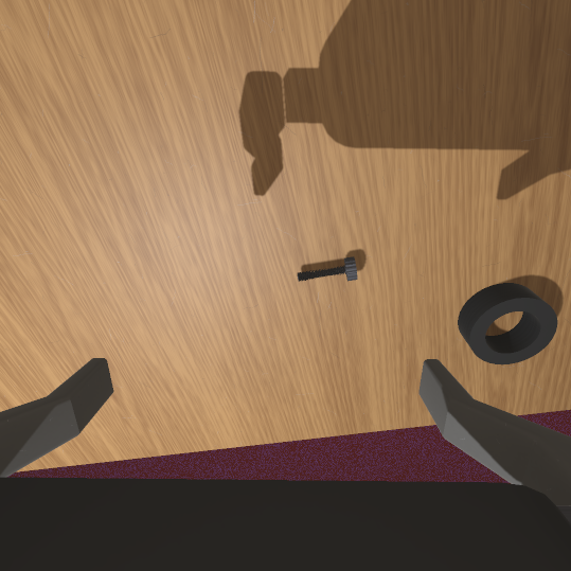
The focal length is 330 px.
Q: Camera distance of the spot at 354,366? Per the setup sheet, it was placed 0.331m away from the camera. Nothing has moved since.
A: The camera is separated from the spot at 354,366 by 0.331m.
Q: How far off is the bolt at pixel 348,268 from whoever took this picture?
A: Relative to the camera, the bolt at pixel 348,268 sits at a depth of 0.263m.
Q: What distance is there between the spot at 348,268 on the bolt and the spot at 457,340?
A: The 3D distance between the spot at 348,268 on the bolt and the spot at 457,340 comes to 0.137m.
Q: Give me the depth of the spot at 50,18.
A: In camera coordinates, the spot at 50,18 has a depth of 0.214m.
